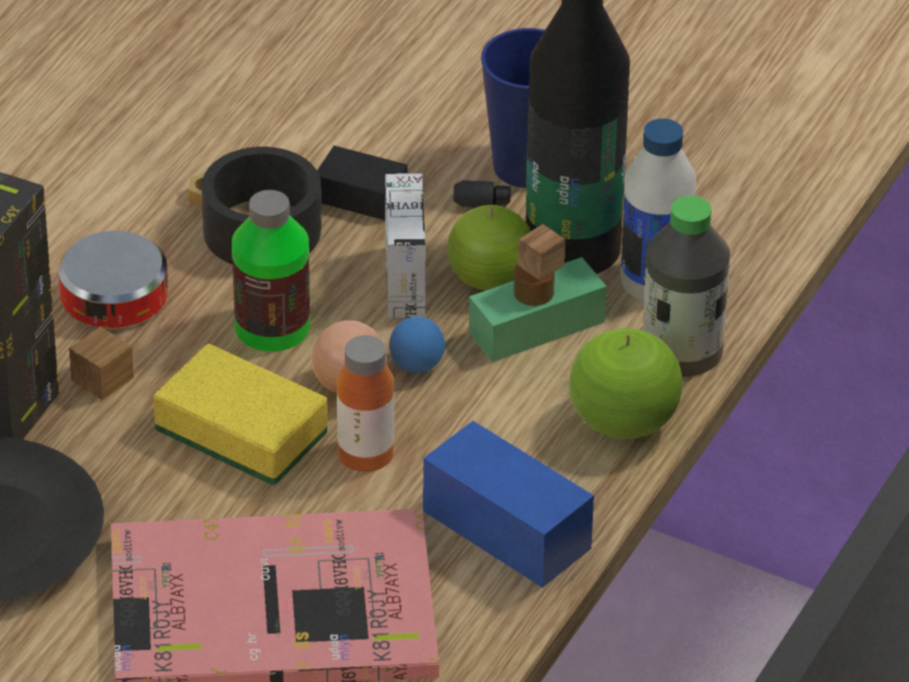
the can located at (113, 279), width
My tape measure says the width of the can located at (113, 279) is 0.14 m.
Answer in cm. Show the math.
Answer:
Real size = 14.0 cm (as stated)
Answer: 14.0 cm
